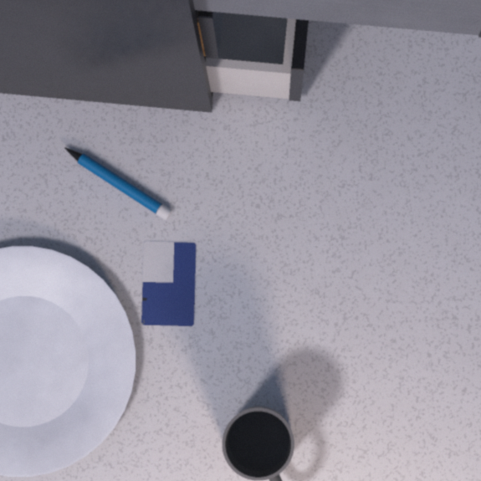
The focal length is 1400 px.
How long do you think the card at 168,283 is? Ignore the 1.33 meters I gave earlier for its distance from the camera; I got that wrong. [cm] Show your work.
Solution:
Depth ≈ 143.8 cm
Edges: (167, 324), (169, 242)
Span in the image = sqrt((169 - 167)^2 + (324 - 242)^2) = 82 px
True span = depth * span in the image / focal length = 143.8 * 82 / 1400 = 8.4 cm
